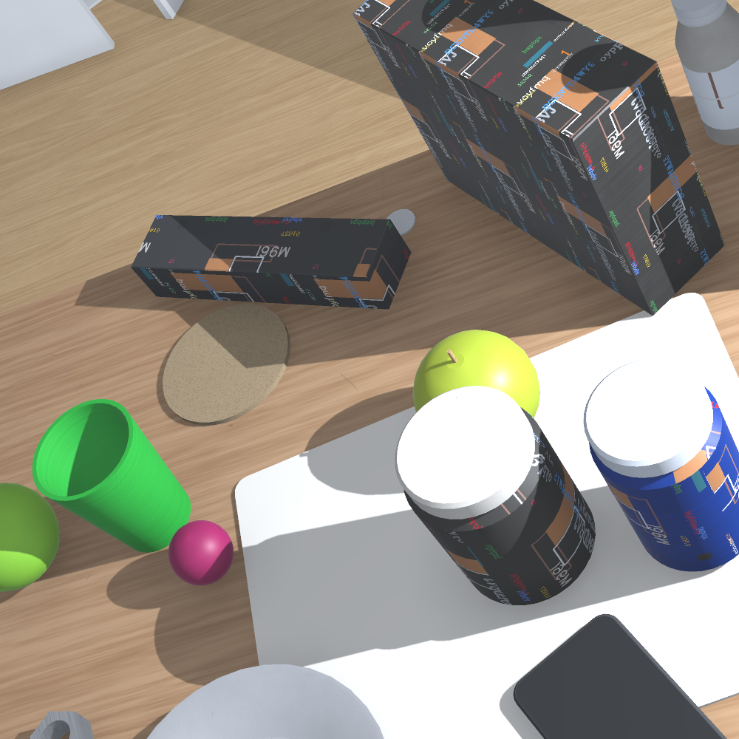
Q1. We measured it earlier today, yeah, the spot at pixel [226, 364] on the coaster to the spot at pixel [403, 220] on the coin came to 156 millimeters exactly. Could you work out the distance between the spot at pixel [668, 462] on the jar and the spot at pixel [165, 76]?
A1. The distance from the spot at pixel [668, 462] on the jar to the spot at pixel [165, 76] is 1870 millimeters.

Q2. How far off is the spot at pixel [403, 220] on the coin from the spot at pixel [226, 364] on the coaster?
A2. As the crow flies, the spot at pixel [226, 364] on the coaster to the spot at pixel [403, 220] on the coin is 156 millimeters.

